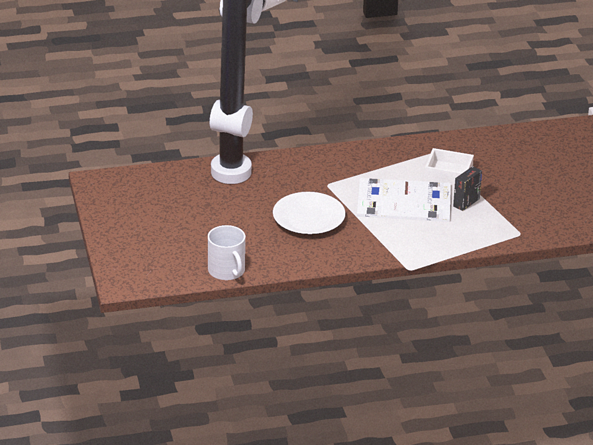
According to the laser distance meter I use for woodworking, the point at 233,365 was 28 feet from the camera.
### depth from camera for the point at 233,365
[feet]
28 feet

